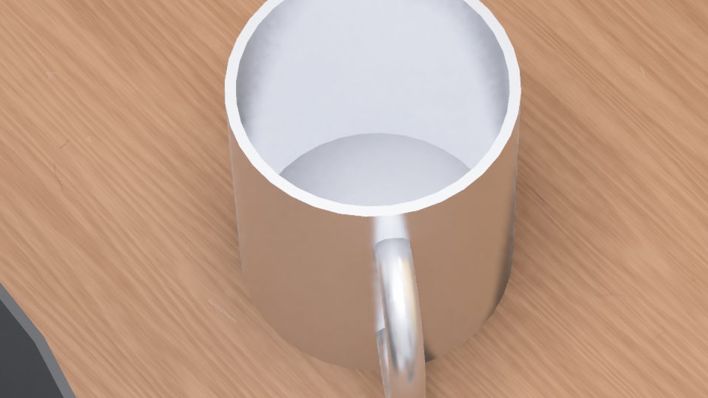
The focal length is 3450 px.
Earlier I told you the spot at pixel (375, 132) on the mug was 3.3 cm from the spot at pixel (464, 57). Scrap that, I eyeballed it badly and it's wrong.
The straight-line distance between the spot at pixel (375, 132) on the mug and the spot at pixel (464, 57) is 6.5 cm.
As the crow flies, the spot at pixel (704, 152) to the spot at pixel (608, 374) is 8 cm.
